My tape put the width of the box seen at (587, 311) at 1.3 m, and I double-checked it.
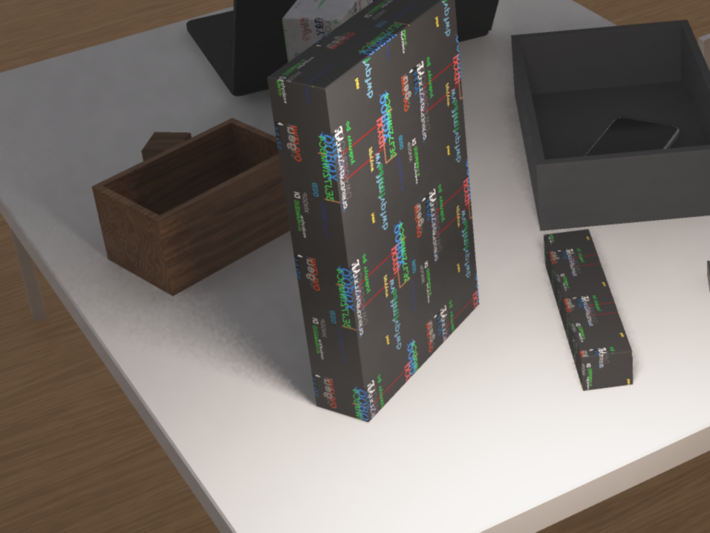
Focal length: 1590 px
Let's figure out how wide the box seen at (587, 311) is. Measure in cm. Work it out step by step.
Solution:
1.3 m can't be right, so I'll go by the picture.
Distance ≈ 139.8 cm
Endpoints: (560, 317), (613, 301)
Apparent size = √((613 − 560)² + (317 − 301)²) = 55 px
True size = distance × apparent size ÷ focal length = 139.8 × 55 ÷ 1590 = 4.8 cm
